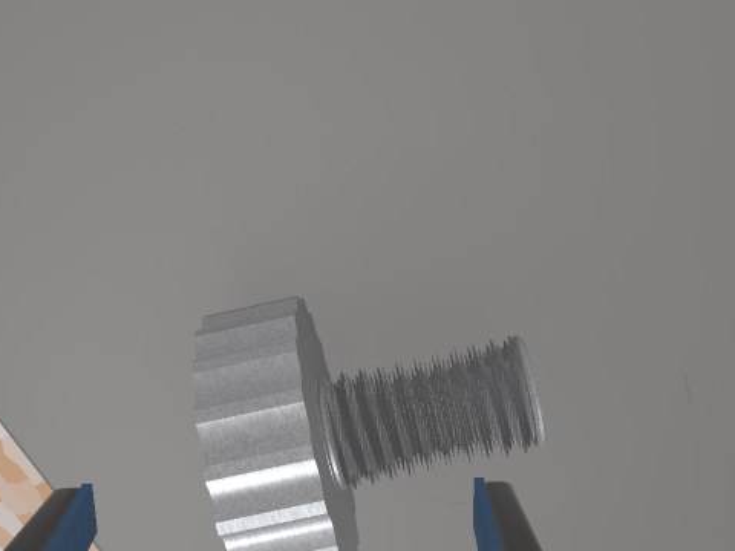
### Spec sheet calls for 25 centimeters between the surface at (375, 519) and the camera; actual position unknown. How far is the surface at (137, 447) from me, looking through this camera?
18.3 centimeters or so.

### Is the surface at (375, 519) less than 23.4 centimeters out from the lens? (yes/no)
yes

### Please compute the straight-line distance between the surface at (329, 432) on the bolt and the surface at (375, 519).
Close to 5.8 centimeters.

